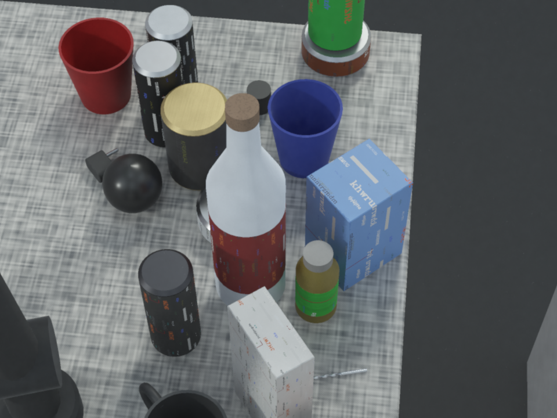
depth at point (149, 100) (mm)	1275
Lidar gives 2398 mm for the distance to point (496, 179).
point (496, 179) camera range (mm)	2398
